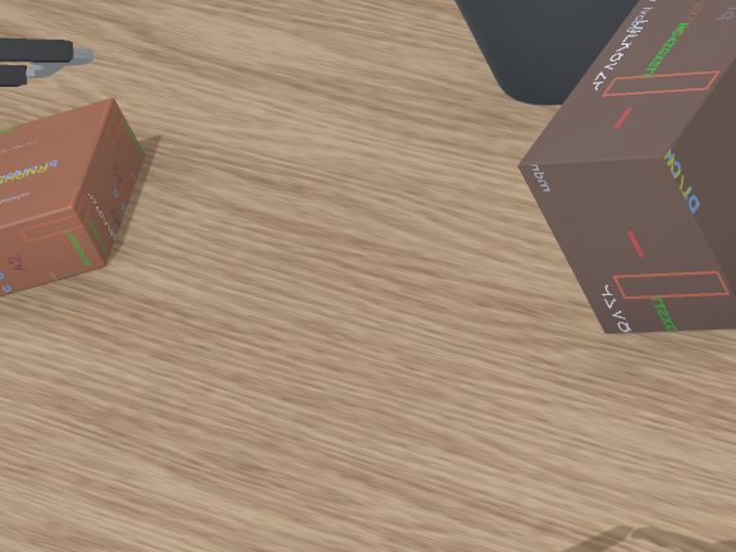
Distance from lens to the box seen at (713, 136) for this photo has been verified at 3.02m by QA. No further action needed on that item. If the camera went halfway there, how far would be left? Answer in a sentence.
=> That would be 1.51m.
